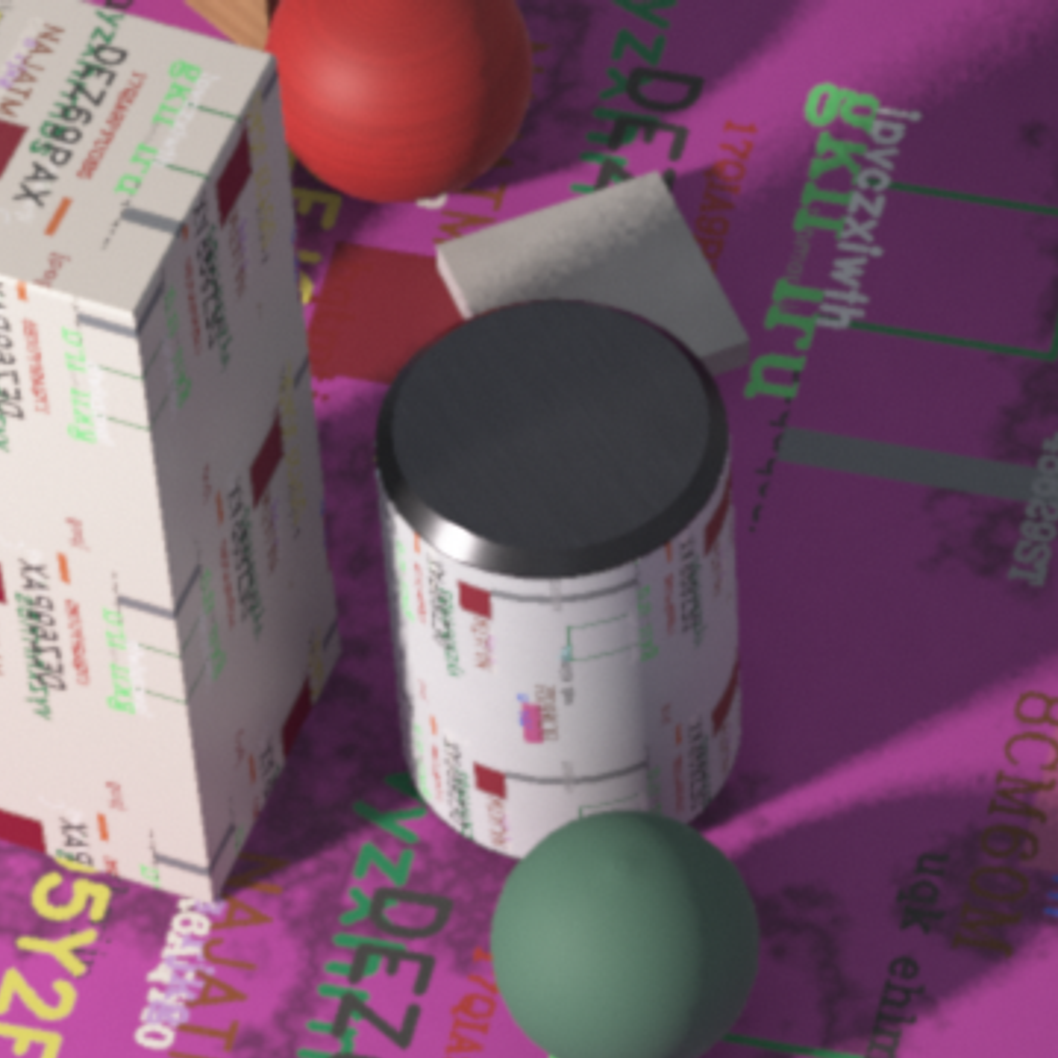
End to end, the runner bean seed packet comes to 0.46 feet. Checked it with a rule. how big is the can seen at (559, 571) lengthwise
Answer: 0.4 feet
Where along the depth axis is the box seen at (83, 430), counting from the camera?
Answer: 5.4 feet
